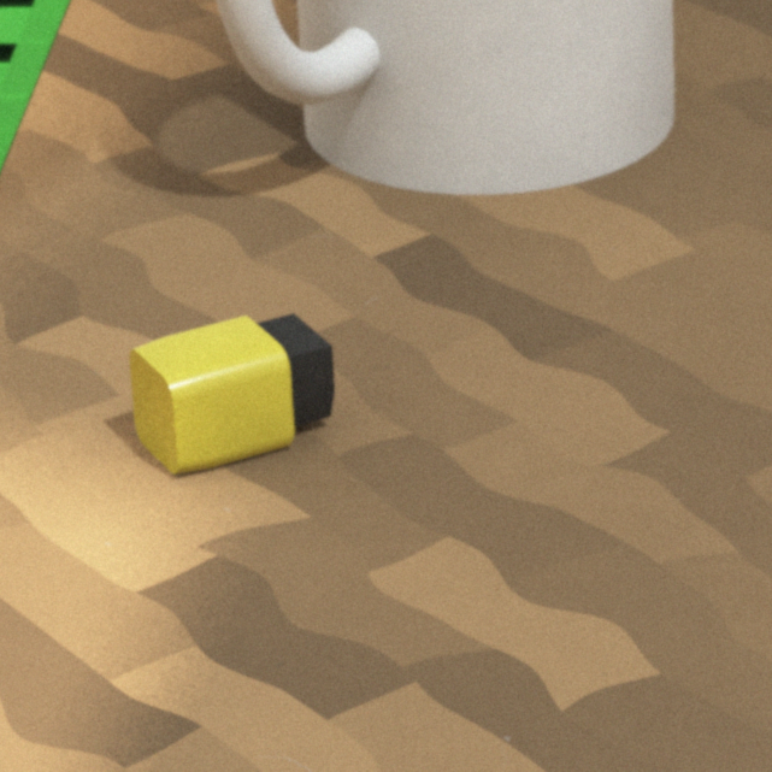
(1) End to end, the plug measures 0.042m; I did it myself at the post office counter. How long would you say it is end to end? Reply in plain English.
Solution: The overall length of the plug works out to 0.042m.
